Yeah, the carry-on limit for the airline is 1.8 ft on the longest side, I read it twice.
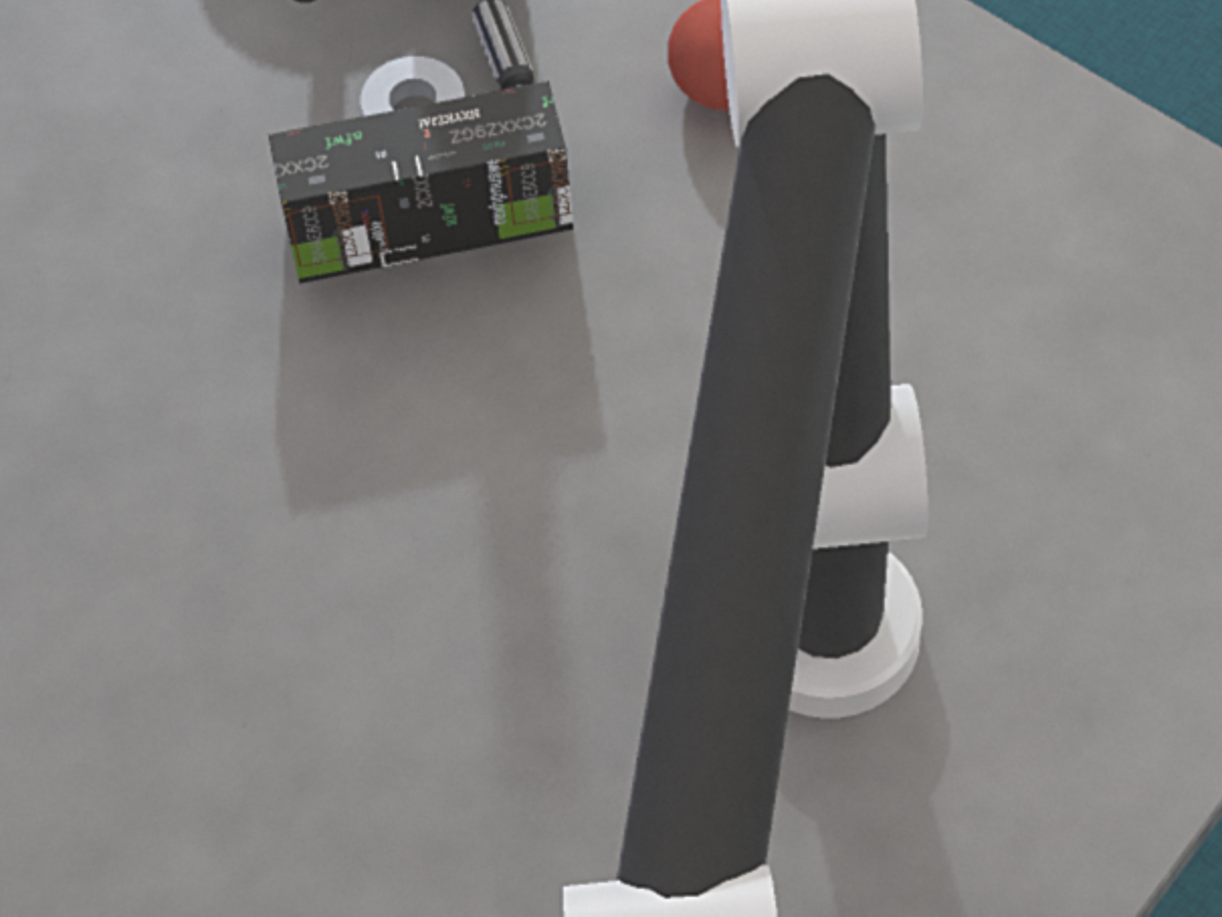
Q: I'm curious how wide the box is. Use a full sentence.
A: The span of the box from edge to edge is 0.3 ft.
